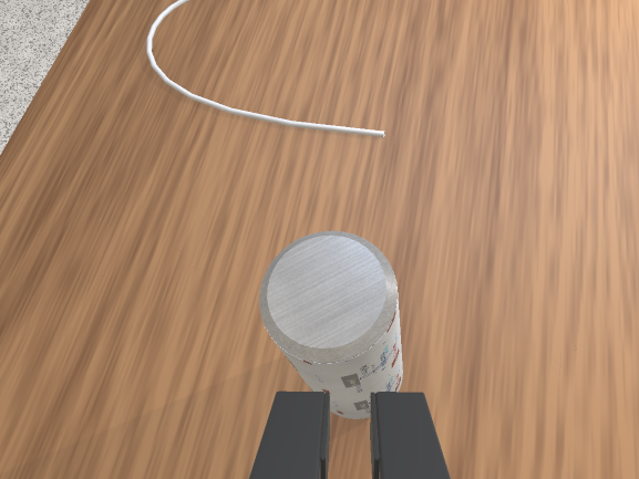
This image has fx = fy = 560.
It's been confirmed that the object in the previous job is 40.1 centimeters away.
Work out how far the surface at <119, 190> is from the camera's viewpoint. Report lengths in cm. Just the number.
41.3
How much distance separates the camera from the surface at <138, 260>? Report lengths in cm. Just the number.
38.4
